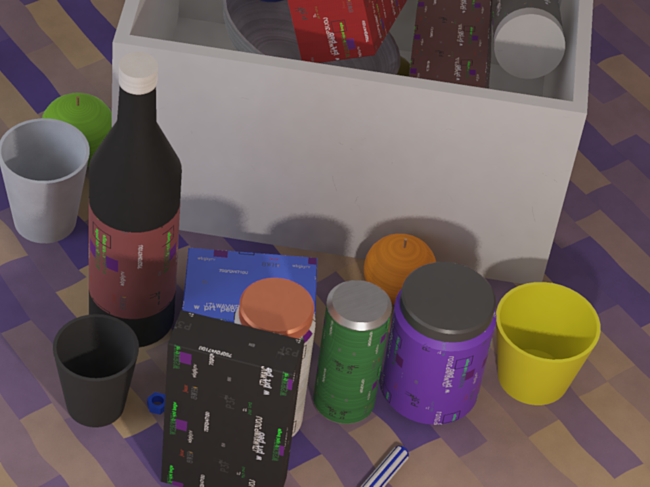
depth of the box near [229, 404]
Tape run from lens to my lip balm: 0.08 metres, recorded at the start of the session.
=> 1.5 metres
